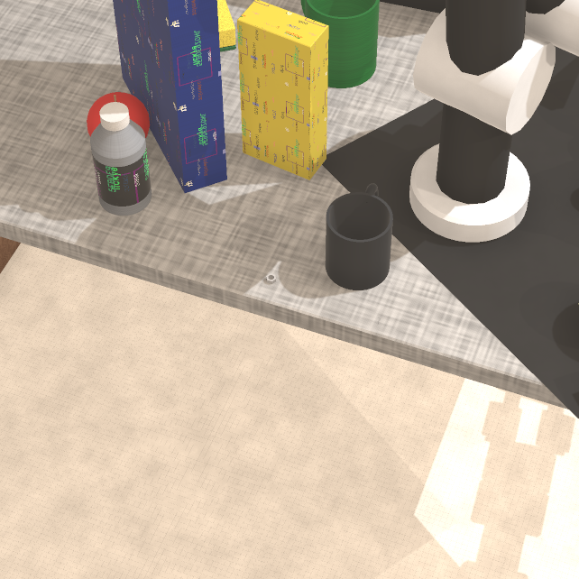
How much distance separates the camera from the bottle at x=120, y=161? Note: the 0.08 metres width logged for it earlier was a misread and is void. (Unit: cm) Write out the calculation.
Real span: about 5.7 cm
Edge pixels: (93, 162), (146, 155)
Span in the image = sqrt((146 - 93)^2 + (162 - 155)^2) = 53 px
Focal length: about 1460 px
Depth = focal length * real span / span in the image = 1460 * 5.7 / 53 = 157.0 cm
